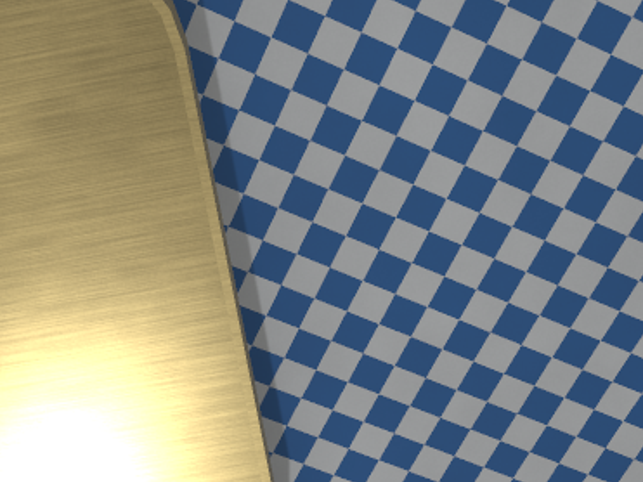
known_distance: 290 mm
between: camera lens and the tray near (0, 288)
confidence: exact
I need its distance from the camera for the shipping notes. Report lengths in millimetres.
290
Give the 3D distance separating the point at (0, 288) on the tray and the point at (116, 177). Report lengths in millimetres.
51
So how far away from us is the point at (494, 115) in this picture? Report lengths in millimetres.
289
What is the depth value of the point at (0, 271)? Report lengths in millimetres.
288
